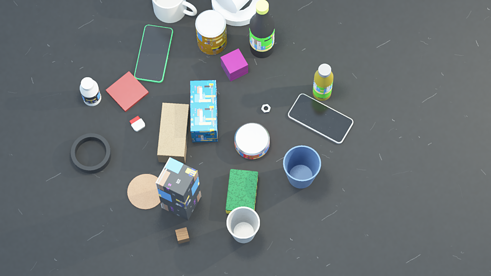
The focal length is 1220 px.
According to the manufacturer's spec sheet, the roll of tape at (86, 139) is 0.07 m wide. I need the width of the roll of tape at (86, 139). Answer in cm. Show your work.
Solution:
Physical size ≈ 7.0 cm (as stated)
So the width is 7.0 cm.
